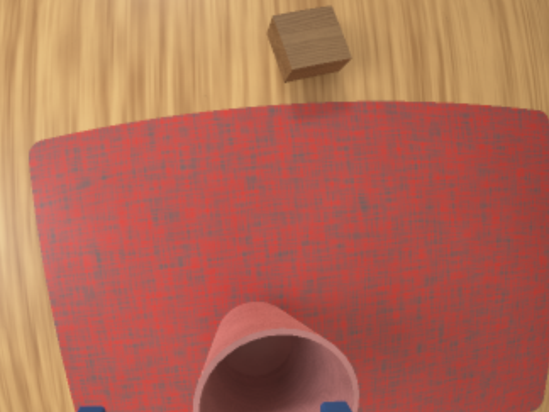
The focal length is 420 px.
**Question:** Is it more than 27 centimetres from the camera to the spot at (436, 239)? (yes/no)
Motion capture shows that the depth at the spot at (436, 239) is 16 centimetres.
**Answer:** no

